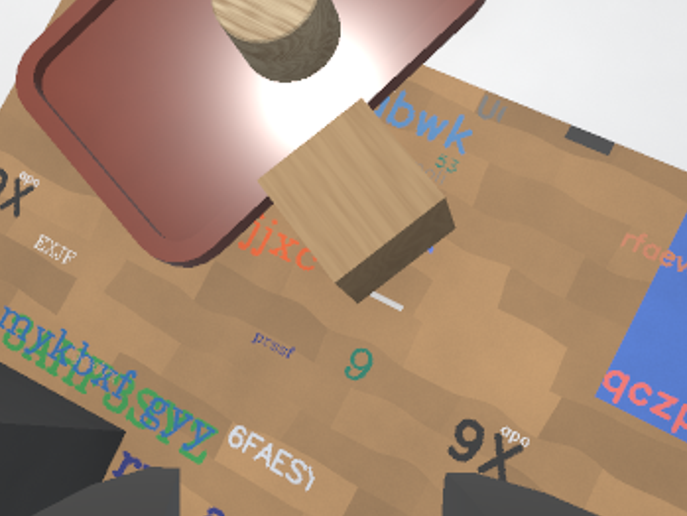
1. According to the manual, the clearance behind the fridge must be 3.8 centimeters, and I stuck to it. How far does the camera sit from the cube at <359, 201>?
~30.9 centimeters
